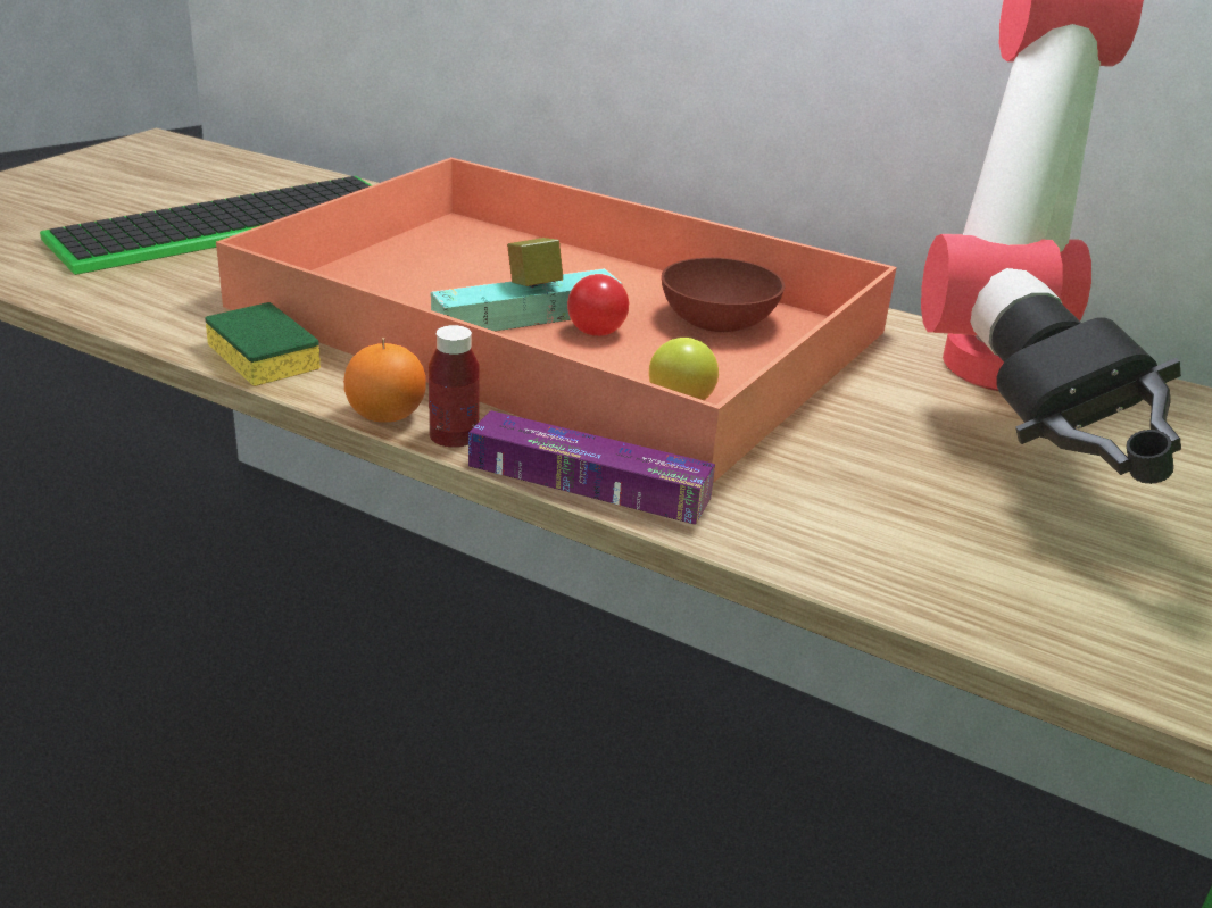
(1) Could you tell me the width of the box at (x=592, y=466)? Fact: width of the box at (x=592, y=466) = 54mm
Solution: The physical width of the box at (x=592, y=466) comes out to 54mm.
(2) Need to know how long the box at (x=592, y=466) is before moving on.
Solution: The overall length of the box at (x=592, y=466) works out to 223mm.
